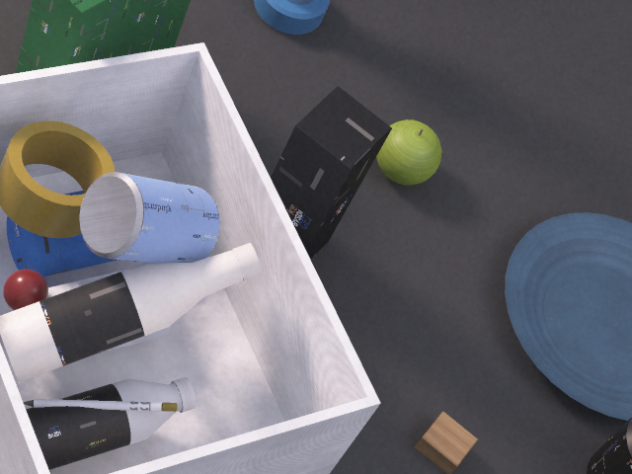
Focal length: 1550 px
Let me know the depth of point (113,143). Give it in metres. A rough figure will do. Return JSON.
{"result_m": 1.6}
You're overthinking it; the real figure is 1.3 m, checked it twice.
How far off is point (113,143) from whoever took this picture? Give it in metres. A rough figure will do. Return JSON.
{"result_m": 1.3}
